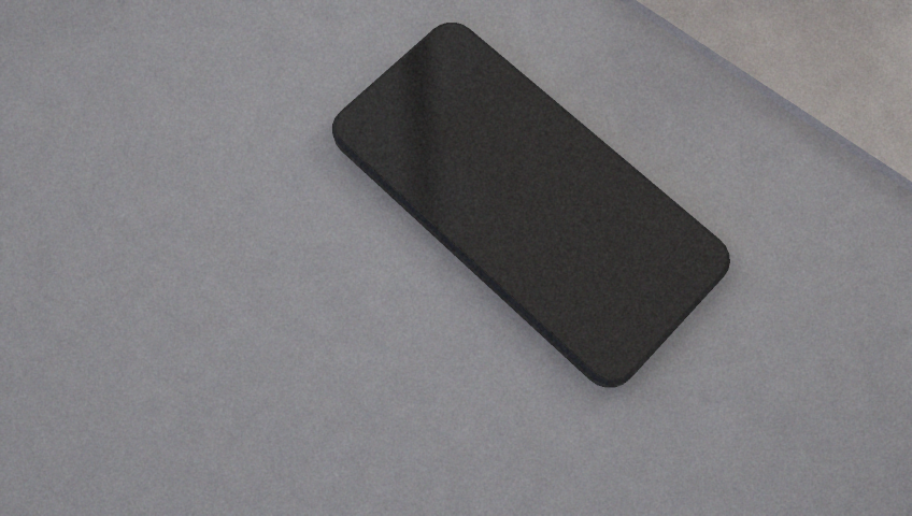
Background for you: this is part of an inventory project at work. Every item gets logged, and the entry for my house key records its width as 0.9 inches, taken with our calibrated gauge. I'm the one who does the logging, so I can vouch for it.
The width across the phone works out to 3 inches.
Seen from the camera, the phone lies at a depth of 13.7 inches.
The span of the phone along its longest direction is 6 inches.
